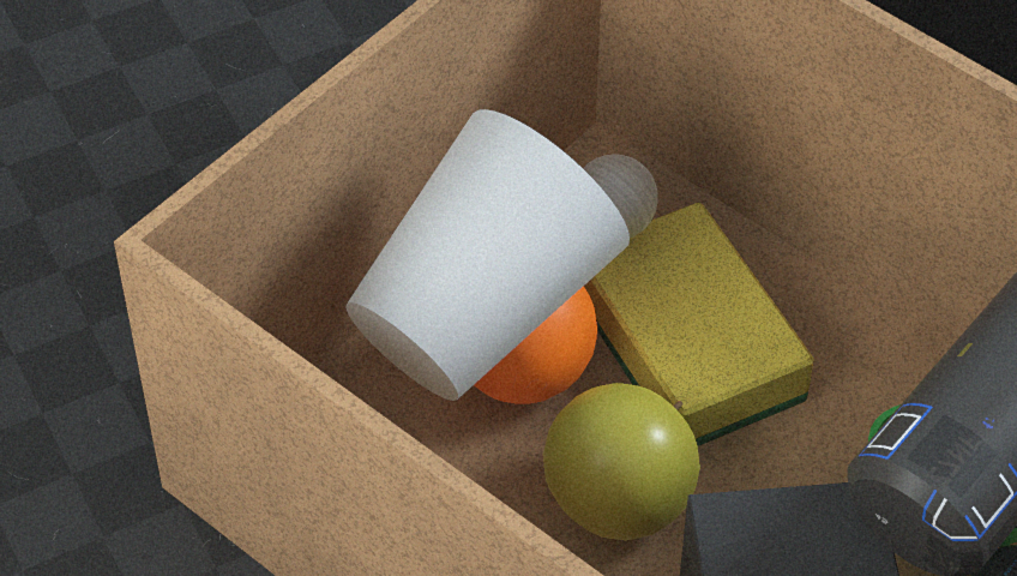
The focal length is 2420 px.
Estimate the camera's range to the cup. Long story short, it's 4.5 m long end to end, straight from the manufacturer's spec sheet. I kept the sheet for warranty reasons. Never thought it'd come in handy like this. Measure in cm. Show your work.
4.5 m can't be right, so I'll go by the picture.
True size ≈ 11.7 cm
Edge pixels: (379, 350), (570, 158)
Size in the image = √((570 - 379)² + (350 - 158)²) = 271 px
Distance = focal length · true size / size in the image = 2420 · 11.7 / 271 = 104.5 cm
